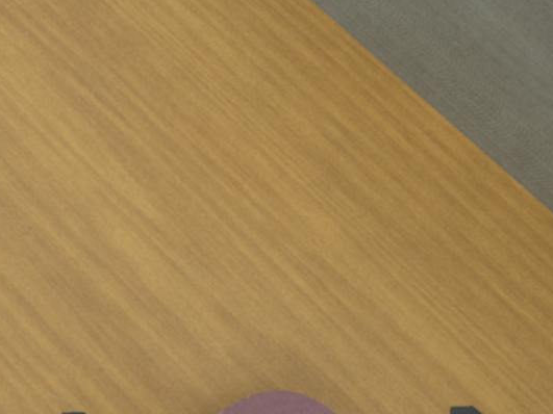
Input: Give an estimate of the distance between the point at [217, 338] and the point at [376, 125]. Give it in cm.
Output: about 13.6 cm
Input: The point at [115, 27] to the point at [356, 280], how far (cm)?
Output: about 17 cm
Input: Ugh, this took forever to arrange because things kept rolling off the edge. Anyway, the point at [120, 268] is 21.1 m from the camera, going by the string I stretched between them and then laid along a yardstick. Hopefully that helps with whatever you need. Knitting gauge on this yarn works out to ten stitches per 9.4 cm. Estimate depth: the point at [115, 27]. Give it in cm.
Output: about 25.8 cm
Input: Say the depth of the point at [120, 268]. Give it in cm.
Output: 21.1 m can't be right. It looks like about 21.1 cm.
